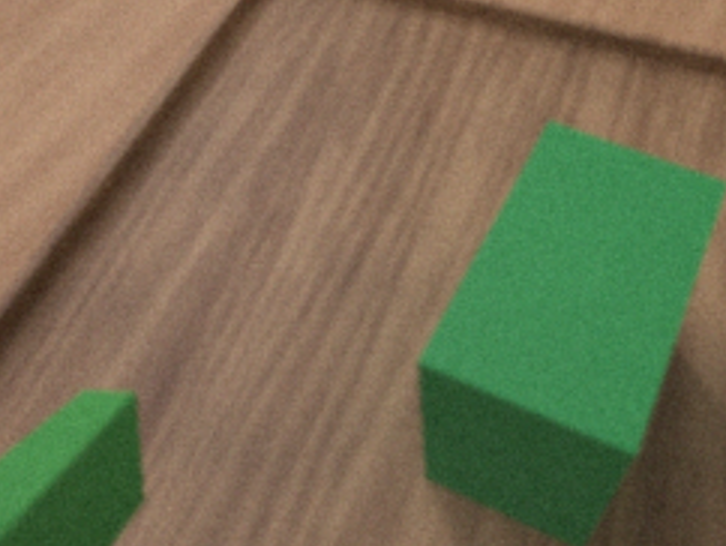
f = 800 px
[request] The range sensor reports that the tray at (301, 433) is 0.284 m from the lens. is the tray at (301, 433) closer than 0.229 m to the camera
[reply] nope
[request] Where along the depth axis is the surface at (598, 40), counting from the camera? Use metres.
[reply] Depth: 0.371 m.
